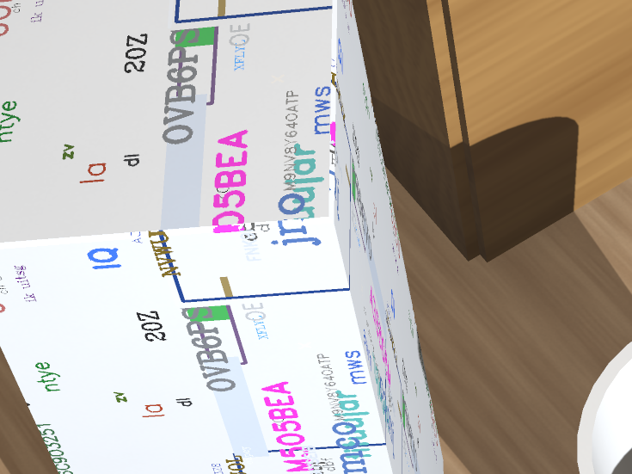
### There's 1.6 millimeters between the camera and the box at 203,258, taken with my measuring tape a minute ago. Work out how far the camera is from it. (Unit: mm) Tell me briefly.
Roughly 387 millimeters. The 1.6 millimeters figure must have the wrong number or unit.

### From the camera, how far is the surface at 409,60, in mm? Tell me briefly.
Somewhere near 563 millimeters.

